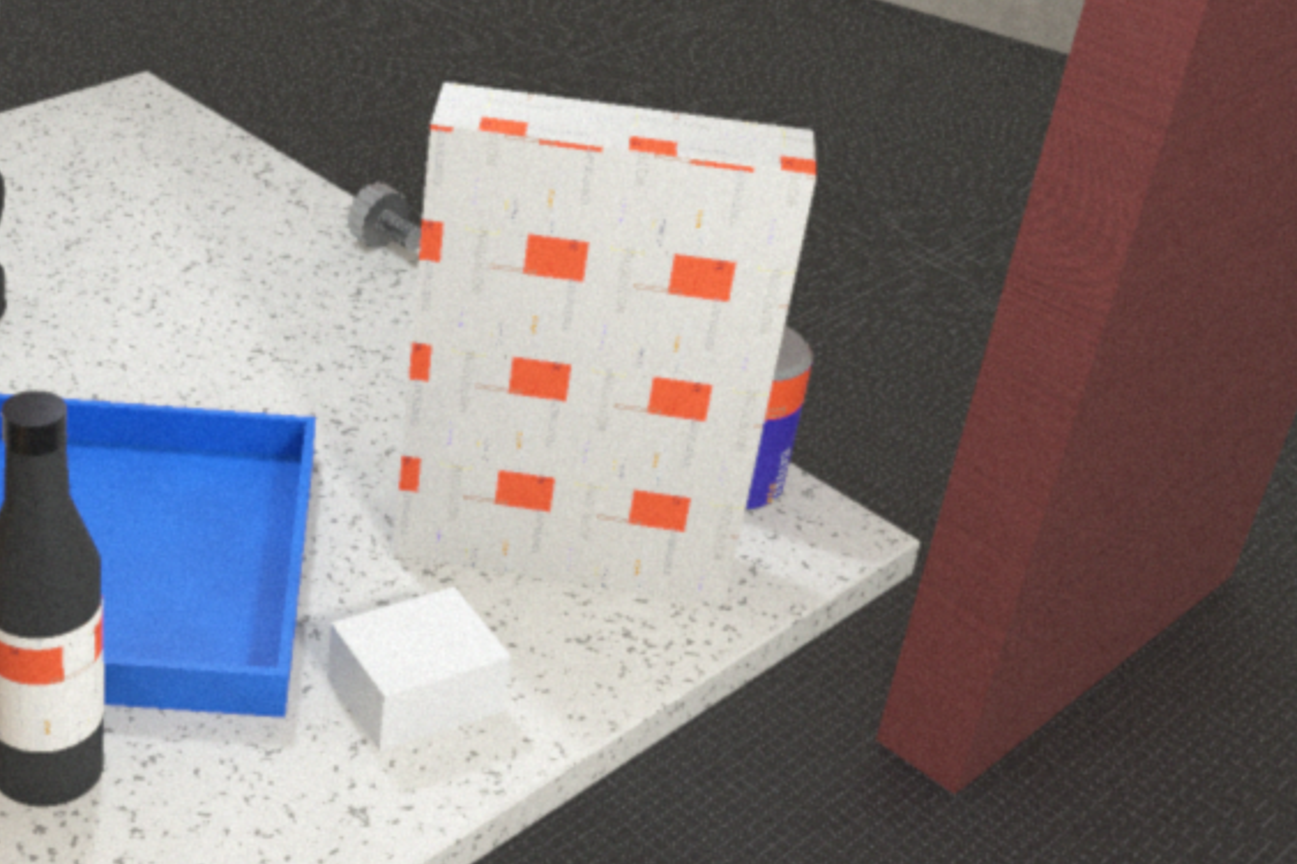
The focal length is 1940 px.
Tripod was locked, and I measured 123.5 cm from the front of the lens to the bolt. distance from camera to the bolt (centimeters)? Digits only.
123.5

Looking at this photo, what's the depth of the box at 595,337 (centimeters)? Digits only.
90.2

